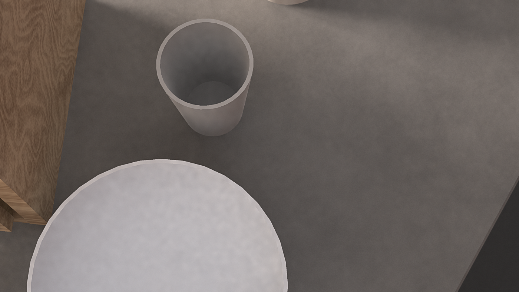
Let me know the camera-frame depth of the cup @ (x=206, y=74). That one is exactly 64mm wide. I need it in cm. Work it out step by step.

Real size = 6.4 cm (as stated)
Edge pixels: (172, 101), (250, 46)
Size in the image = sqrt((250 - 172)^2 + (101 - 46)^2) = 95 px
Focal length ≈ 970 px
Distance = focal length * real size / size in the image = 970 * 6.4 / 95 = 65.3 cm
